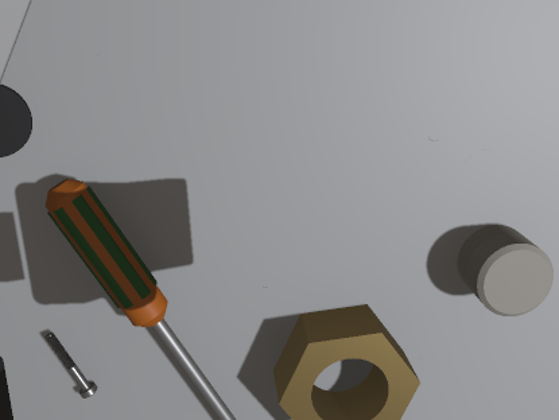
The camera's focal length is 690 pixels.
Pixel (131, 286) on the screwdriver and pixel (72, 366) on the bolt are 38 mm apart.
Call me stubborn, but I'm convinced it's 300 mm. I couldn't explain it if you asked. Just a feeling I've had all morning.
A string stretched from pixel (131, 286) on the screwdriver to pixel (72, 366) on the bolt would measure 38 mm.
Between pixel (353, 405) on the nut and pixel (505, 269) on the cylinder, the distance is 67 mm.
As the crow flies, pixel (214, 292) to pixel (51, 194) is 59 mm.
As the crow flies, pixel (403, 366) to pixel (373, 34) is 100 mm.
